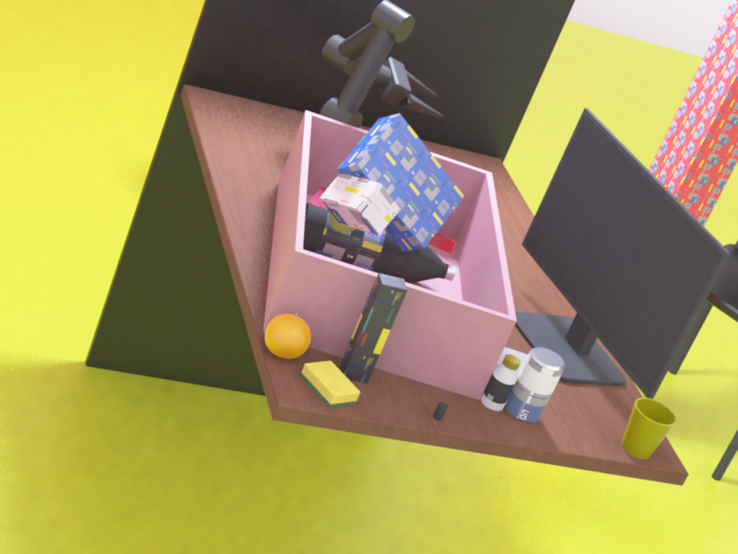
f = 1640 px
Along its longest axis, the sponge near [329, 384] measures 10 centimeters.
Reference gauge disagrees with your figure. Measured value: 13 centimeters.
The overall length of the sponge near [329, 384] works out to 13 centimeters.
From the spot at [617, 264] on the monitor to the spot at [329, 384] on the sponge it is 89 centimeters.
